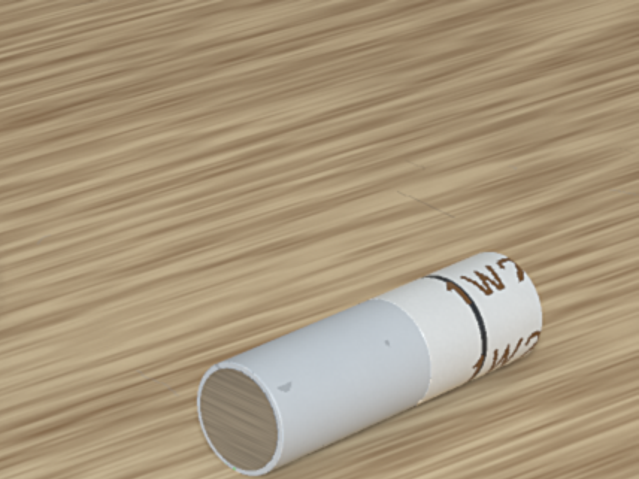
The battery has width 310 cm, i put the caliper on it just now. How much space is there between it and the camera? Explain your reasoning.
310 cm can't be right, so I'll go by the picture.
Physical size ≈ 2.1 cm
Edges: (346, 309), (393, 416)
Size in pixels = √((393 − 346)² + (416 − 309)²) = 117 px
Focal length ≈ 3860 px
Distance = focal length × physical size / size in pixels = 3860 × 2.1 / 117 = 69.3 cm
